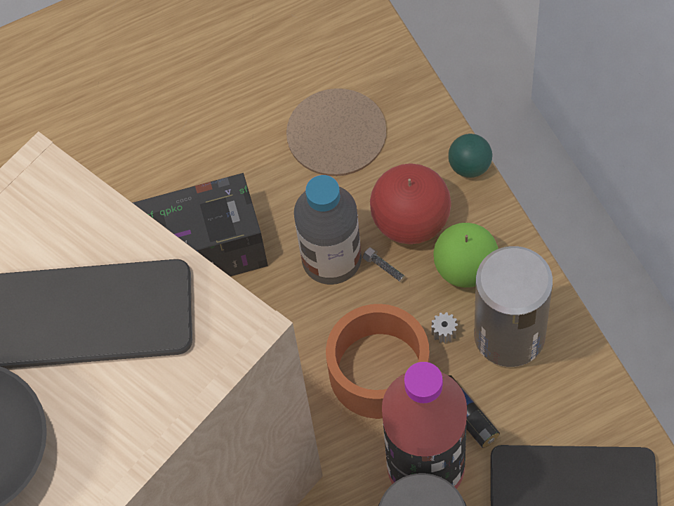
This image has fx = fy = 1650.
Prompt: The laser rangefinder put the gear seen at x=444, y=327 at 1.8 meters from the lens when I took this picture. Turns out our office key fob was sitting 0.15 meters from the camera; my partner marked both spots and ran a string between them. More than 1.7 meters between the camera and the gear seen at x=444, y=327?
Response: Yes.

